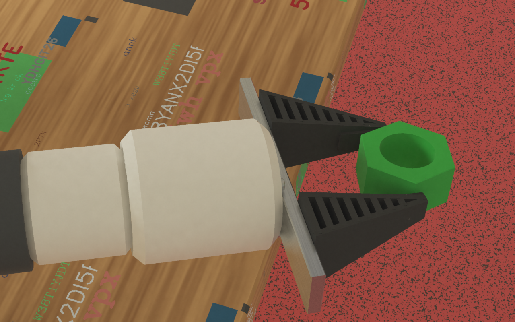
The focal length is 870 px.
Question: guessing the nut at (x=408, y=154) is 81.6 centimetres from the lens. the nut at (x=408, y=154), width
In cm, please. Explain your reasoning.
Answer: Depth ≈ 38.3 cm
Endpoints: (358, 151), (453, 176)
Size in the image = √((453 − 358)² + (176 − 151)²) = 98 px
Actual size = depth × size in the image / focal length = 38.3 × 98 / 870 = 4.3 cm
